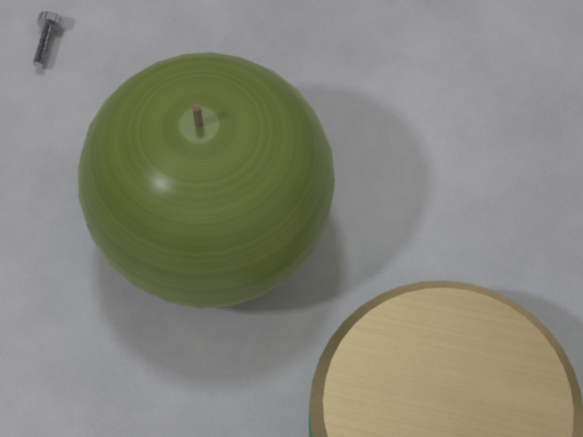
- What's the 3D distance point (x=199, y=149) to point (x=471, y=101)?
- About 136 millimetres, straight-line.
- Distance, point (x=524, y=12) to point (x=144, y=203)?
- Around 189 millimetres, point to point.
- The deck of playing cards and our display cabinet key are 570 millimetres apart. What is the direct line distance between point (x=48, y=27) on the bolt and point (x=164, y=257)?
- It comes to 137 millimetres.
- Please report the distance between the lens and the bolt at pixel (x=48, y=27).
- Looks like 468 millimetres.
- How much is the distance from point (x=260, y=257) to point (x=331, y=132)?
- Just about 94 millimetres.
